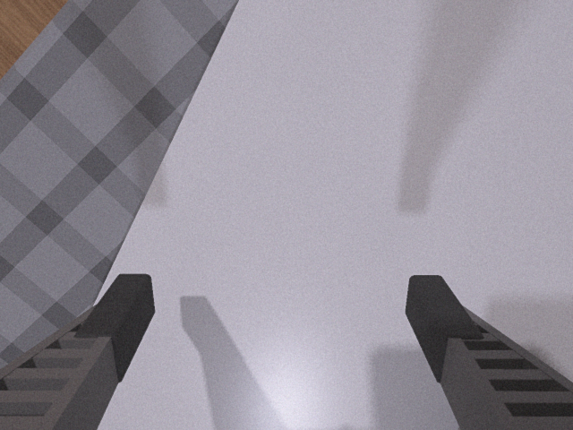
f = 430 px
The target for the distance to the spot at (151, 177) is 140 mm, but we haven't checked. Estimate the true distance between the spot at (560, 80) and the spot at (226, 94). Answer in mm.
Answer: 88
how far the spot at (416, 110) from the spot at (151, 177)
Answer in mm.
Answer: 77
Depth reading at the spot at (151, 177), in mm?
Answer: 125
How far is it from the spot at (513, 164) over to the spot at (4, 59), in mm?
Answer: 839
